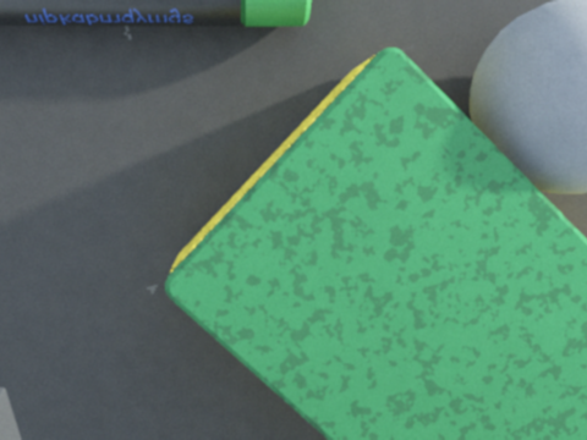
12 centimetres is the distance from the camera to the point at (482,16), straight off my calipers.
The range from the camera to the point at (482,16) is 12 centimetres.
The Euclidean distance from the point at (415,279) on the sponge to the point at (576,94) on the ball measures 3.4 centimetres.
